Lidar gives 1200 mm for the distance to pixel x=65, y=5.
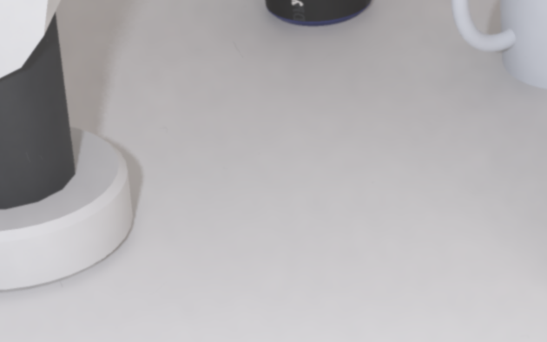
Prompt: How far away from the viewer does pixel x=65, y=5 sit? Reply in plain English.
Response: The camera is 1200 mm from pixel x=65, y=5.

